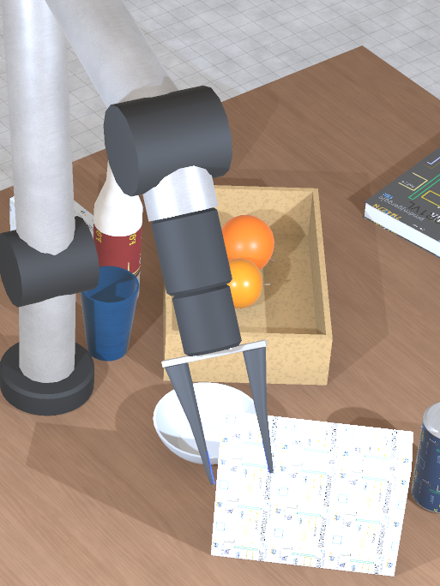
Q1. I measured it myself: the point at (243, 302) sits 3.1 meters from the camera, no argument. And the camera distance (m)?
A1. 3.1 meters

